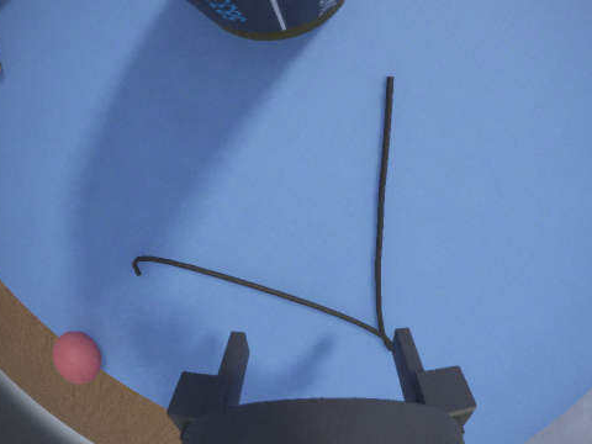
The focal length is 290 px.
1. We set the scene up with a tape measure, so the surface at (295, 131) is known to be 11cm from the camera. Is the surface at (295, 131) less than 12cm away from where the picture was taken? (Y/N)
Y
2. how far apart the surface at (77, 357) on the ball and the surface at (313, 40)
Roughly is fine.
about 22cm
